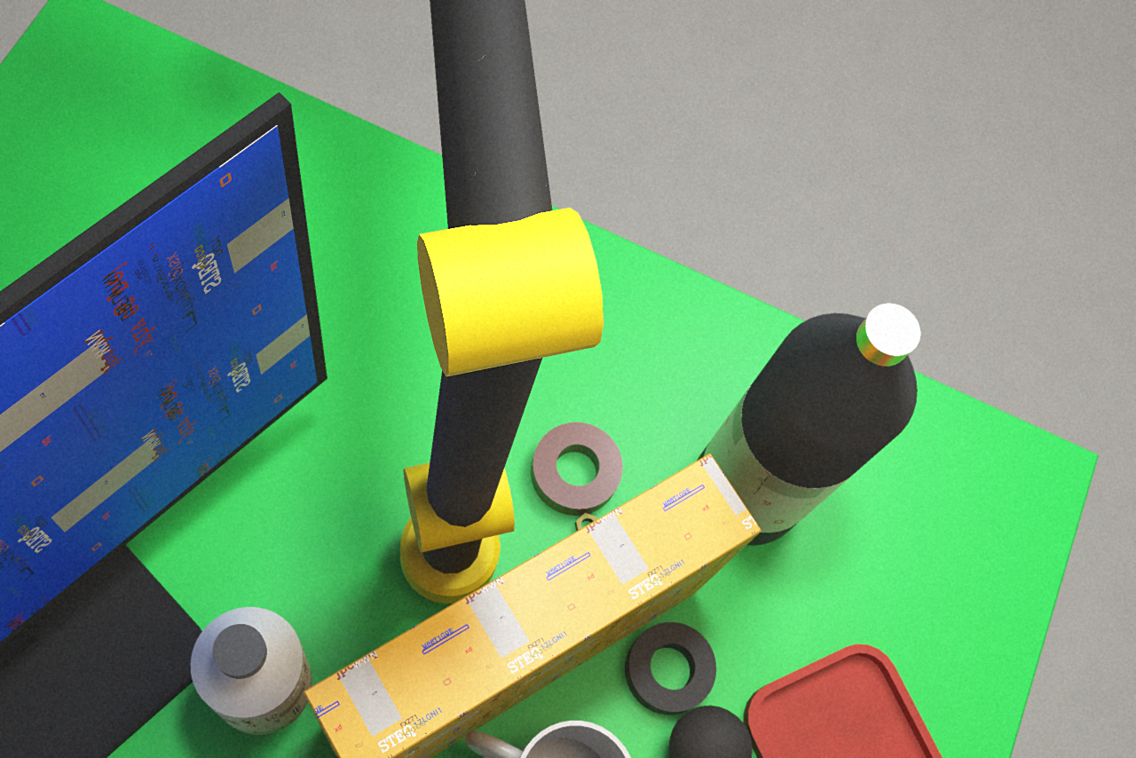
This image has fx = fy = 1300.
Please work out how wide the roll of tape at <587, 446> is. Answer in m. ~0.066 m
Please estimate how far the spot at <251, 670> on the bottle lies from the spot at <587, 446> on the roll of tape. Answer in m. ~0.313 m
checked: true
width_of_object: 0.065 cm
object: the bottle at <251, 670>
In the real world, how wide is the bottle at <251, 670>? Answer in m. About 0.065 m, going by the photo. Is 0.065 cm a typo?
